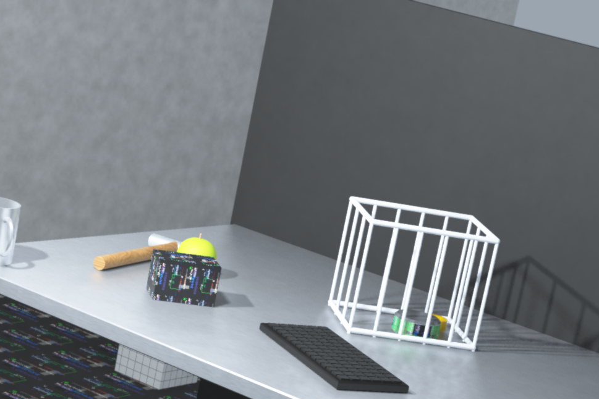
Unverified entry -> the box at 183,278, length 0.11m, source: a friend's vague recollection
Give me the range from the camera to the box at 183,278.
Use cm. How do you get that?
Actual size: about 12.4 cm
Edges: (148, 273), (218, 282)
Size in the image = sqrt((218 - 148)^2 + (282 - 273)^2) = 71 px
Focal length: about 1930 px
Distance from the camera = focal length * actual size / size in the image = 1930 * 12.4 / 71 = 337.1 cm
